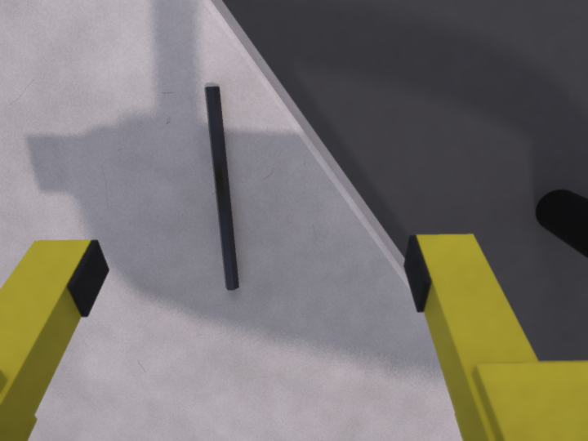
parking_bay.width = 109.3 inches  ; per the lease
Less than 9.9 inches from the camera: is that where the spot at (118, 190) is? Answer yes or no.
yes
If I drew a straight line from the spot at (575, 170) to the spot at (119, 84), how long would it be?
37.8 inches
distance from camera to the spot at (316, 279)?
6.7 inches
